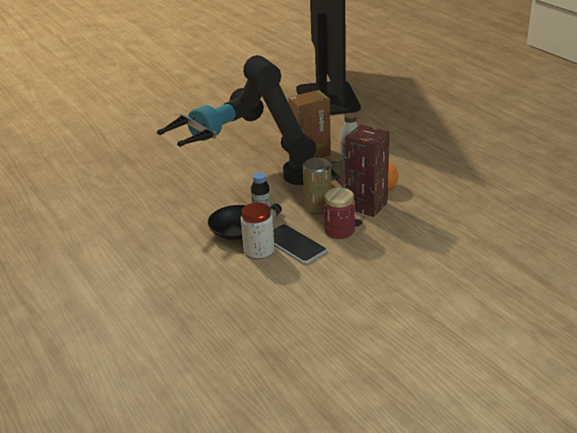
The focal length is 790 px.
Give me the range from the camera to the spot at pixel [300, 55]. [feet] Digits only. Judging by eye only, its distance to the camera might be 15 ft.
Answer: 8.9
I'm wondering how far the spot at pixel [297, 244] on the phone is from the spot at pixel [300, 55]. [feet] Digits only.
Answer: 3.7
